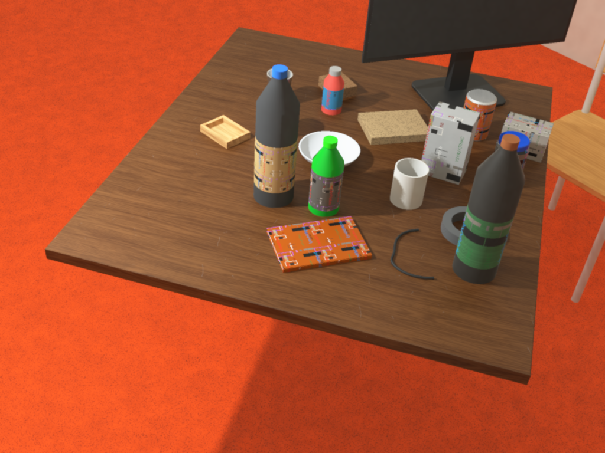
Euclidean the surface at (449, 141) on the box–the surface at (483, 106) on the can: 0.2m
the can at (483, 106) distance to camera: 1.82m
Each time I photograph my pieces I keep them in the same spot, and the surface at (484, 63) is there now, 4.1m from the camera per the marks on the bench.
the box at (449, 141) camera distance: 1.69m
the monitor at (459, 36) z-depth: 1.95m
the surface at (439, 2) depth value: 1.86m
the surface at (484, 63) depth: 4.1m
